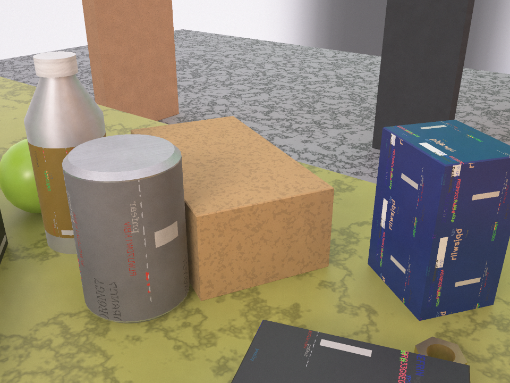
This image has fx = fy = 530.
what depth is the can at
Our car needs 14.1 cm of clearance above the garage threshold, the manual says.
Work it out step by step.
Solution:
Physical span ≈ 7.0 cm
Opposite edges: (74, 237), (185, 219)
Span in pixels = √((185 - 74)² + (237 - 219)²) = 112 px
Distance from the camera = focal length · physical span / span in pixels = 530 · 7.0 / 112 = 33.1 cm
